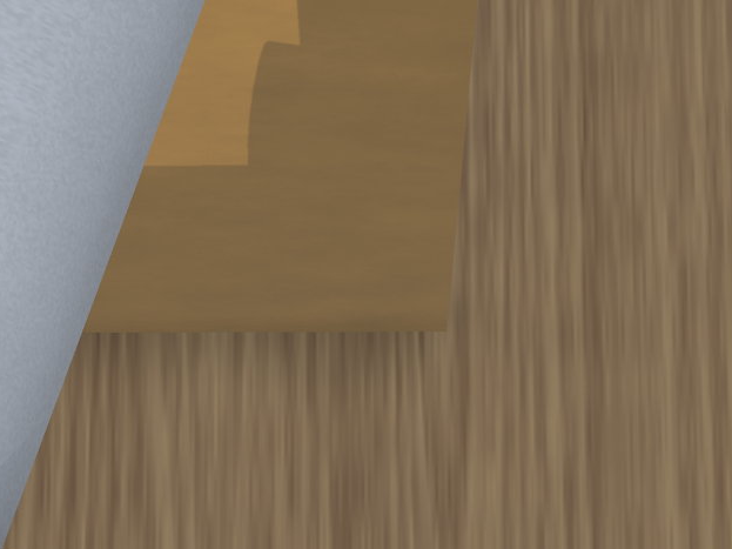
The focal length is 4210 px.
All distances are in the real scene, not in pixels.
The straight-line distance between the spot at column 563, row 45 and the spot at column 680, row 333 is 17 centimeters.
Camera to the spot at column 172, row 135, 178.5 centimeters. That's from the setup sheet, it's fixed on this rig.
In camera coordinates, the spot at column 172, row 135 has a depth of 178.5 centimeters.
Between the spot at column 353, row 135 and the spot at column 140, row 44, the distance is 120.9 centimeters.
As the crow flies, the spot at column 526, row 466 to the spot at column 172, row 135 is 44.1 centimeters.
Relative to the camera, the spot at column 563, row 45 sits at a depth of 221.2 centimeters.
